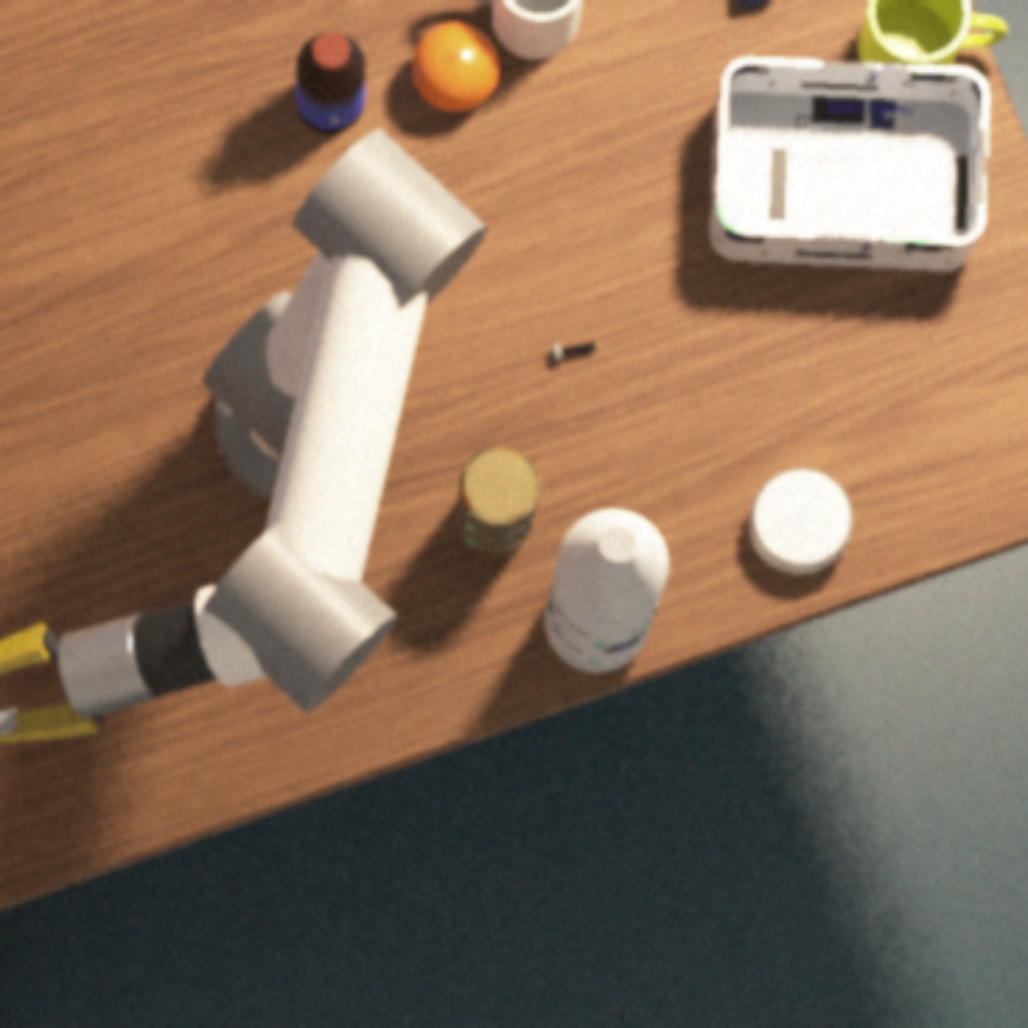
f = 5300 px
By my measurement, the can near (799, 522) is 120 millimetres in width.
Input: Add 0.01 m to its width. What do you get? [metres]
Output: It works out to 0.13 m.
